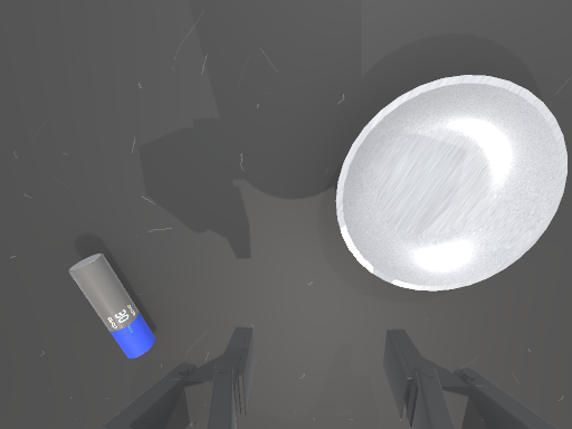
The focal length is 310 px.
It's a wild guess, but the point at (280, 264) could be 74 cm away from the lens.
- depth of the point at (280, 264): 18 cm.
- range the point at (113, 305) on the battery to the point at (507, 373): 26 cm.
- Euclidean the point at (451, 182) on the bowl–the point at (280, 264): 10 cm.
